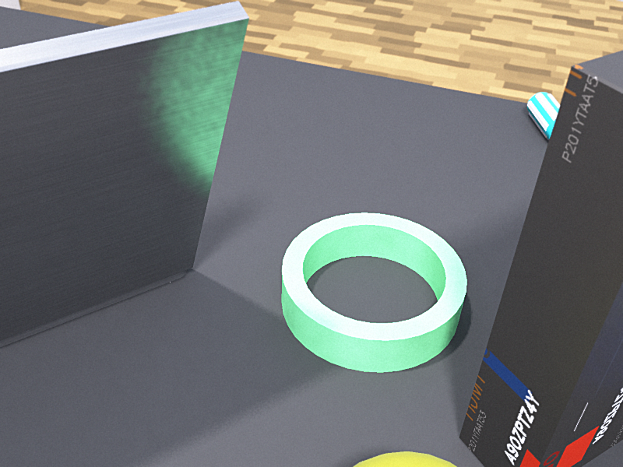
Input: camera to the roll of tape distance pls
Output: Around 32.6 cm
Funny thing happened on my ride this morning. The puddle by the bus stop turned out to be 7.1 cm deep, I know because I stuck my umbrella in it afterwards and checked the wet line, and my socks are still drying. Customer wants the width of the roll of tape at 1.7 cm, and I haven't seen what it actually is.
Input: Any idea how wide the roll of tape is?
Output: Around 9.4 cm
